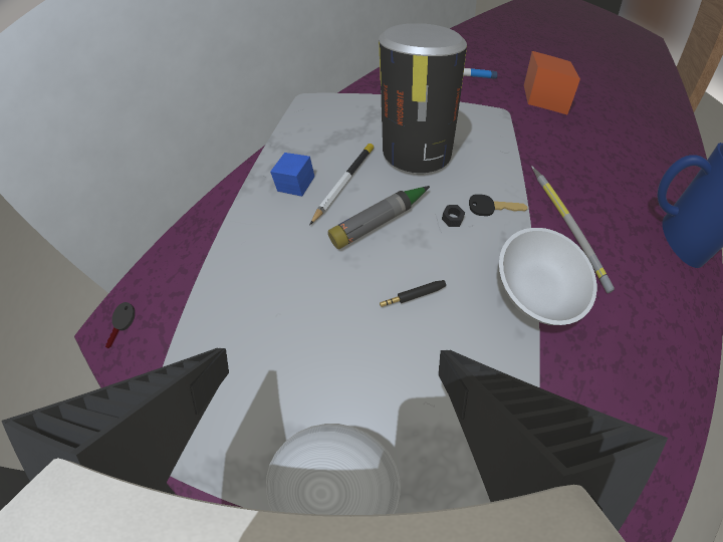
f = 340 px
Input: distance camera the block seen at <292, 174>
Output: I'd estimate 26.7 centimeters.
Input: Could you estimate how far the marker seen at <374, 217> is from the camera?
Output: The camera is 25.1 centimeters from the marker seen at <374, 217>.
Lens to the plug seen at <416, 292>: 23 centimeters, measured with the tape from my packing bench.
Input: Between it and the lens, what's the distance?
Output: From what you told me, 23 centimeters.
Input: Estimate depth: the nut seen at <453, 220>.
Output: The camera is 25.8 centimeters from the nut seen at <453, 220>.
